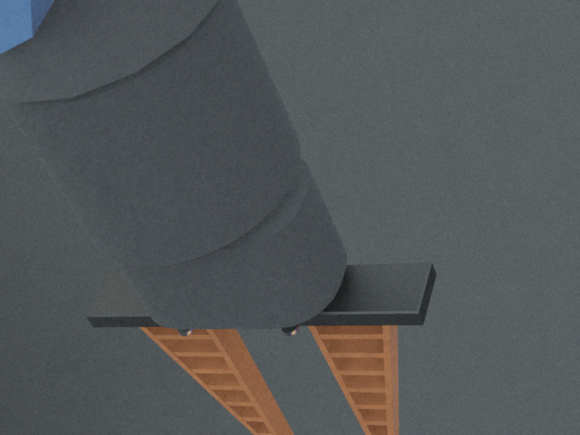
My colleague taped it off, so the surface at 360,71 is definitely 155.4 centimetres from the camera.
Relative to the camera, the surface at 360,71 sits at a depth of 155.4 centimetres.
